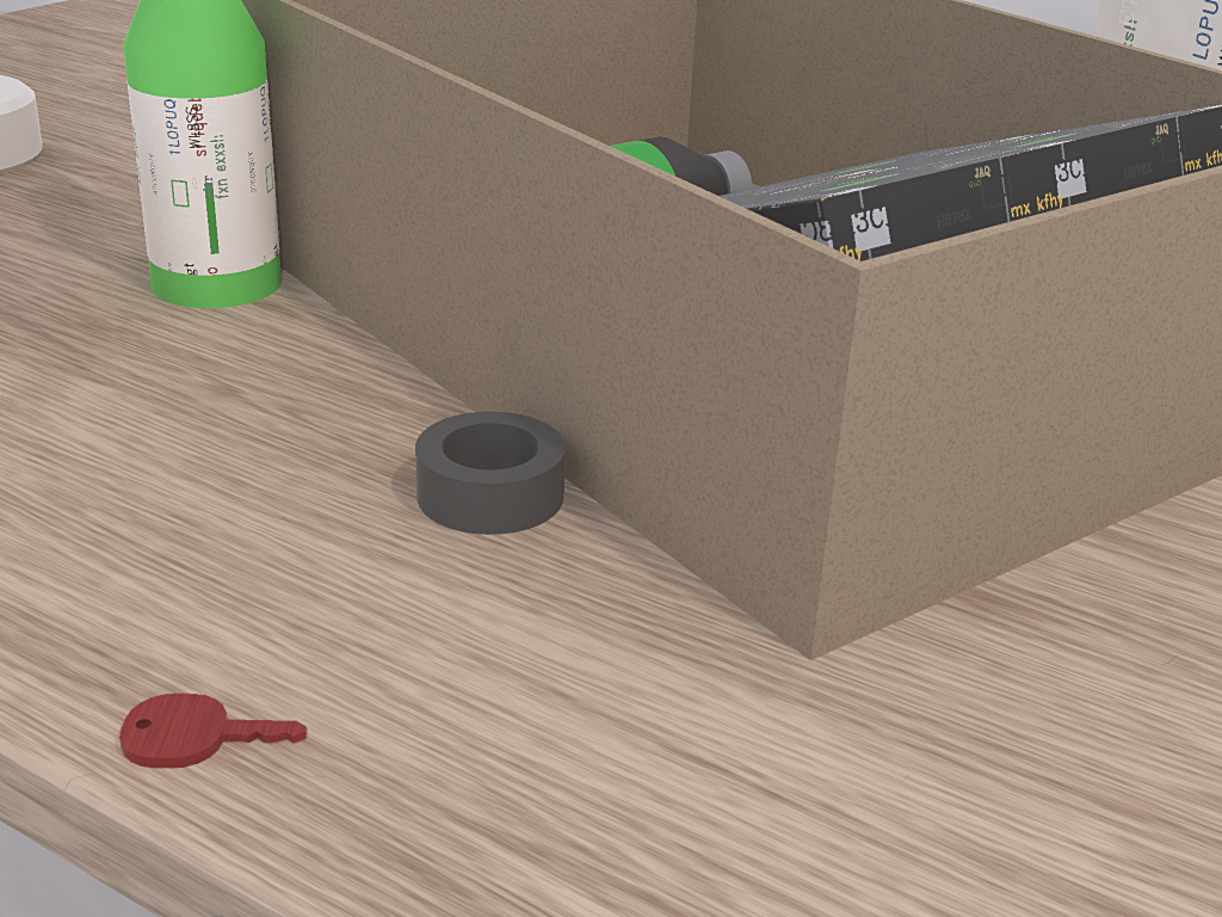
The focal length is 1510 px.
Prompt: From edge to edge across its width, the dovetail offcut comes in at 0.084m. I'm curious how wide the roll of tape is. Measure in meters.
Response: Approx. 0.047m

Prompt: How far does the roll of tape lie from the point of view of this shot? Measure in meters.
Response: Approx. 0.478m

